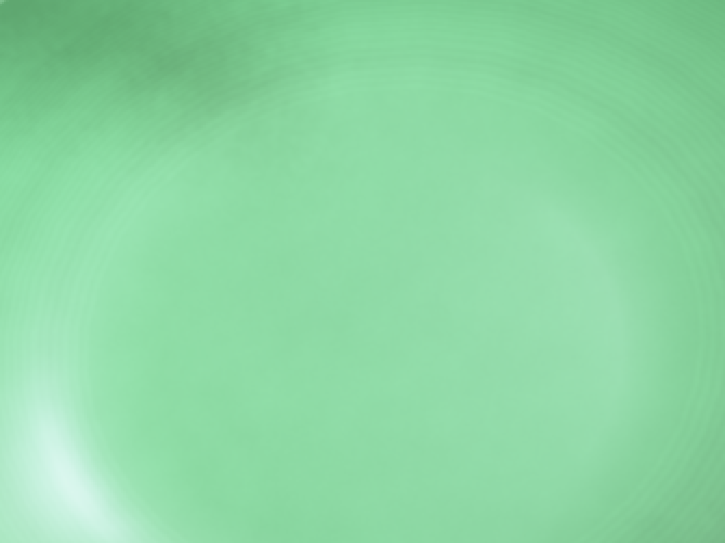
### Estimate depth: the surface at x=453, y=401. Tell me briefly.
The depth of the surface at x=453, y=401 is 18 cm.

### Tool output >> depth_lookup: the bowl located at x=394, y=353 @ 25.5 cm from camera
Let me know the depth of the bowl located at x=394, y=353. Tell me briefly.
The distance between the lens and the bowl located at x=394, y=353 is 25.5 cm.

